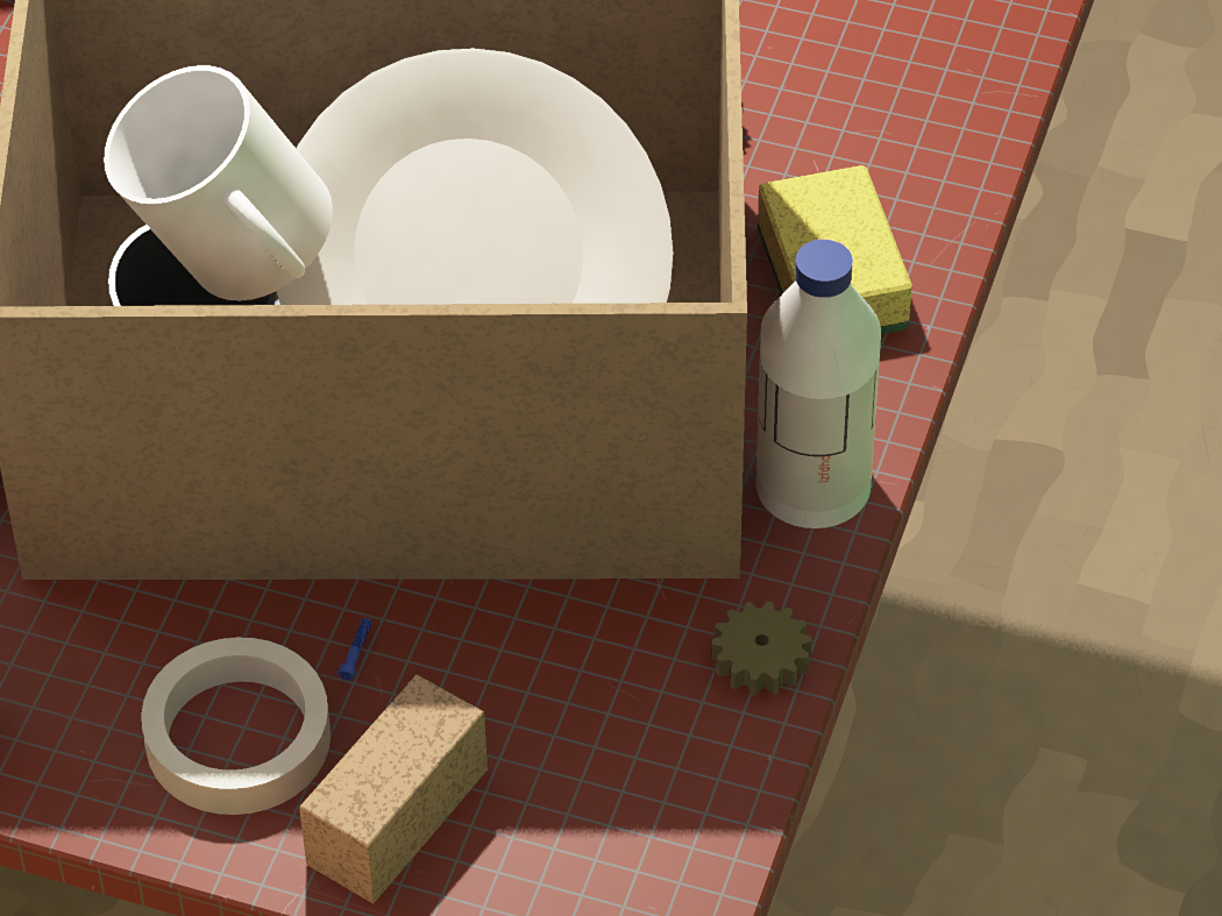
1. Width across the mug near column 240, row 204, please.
Around 0.09 m, I'd say.
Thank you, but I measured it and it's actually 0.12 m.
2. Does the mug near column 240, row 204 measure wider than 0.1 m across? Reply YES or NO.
YES.
